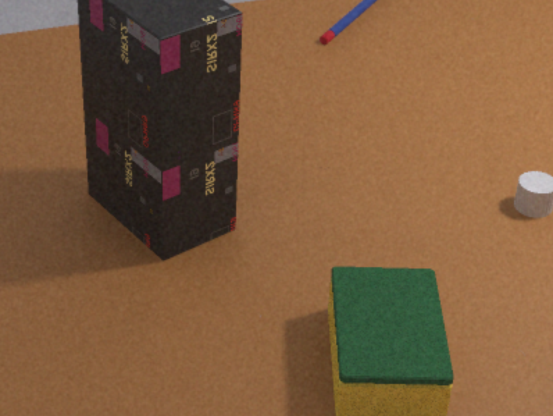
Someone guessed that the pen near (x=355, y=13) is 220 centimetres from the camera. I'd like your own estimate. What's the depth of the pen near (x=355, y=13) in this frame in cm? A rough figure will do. Depth: 114 centimetres.
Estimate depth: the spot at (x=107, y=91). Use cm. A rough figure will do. Estimated at 83 centimetres.
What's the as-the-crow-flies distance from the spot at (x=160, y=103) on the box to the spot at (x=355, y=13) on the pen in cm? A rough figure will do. I'd say 40 centimetres.
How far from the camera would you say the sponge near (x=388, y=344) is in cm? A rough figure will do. It's about 74 centimetres away.
